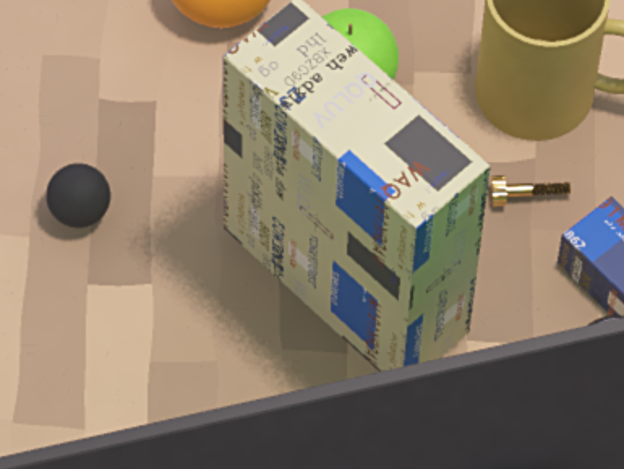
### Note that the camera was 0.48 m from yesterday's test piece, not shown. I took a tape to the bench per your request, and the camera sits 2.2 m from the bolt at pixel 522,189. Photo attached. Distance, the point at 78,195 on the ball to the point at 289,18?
Approx. 0.21 m.

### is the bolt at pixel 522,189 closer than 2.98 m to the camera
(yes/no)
Yes.

